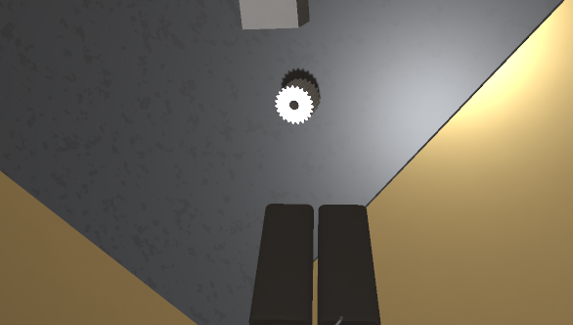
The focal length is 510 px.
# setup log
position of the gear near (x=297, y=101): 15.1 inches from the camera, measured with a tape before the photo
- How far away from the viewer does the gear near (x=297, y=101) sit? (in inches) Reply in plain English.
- 15.1 inches, going by the figure you gave.
